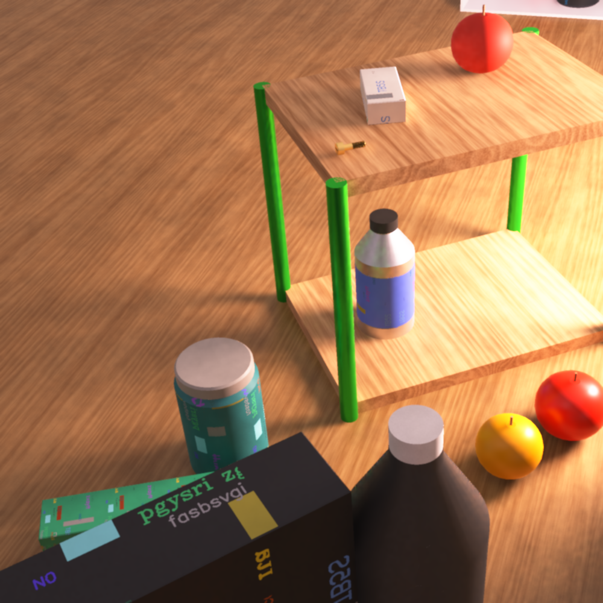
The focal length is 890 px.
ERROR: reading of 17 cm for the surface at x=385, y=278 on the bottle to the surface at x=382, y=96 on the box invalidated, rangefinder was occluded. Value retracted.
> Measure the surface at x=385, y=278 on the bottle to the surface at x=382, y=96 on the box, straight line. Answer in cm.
20.2
